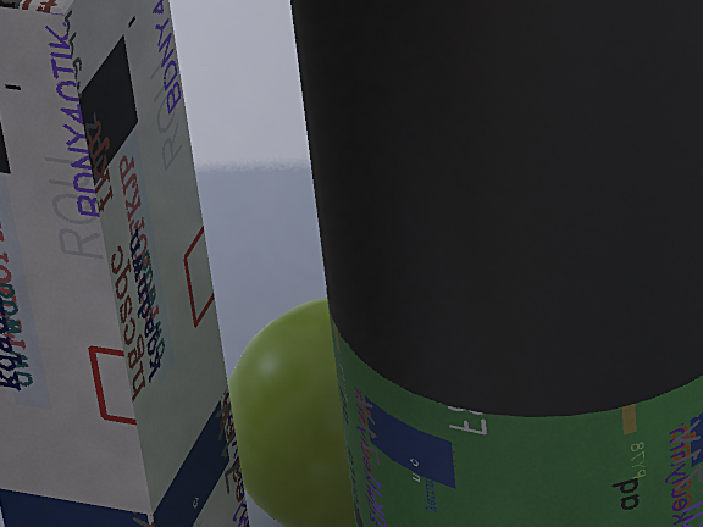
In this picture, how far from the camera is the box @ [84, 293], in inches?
25.7 in

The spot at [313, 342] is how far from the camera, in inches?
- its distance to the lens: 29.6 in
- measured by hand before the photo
29.6 in

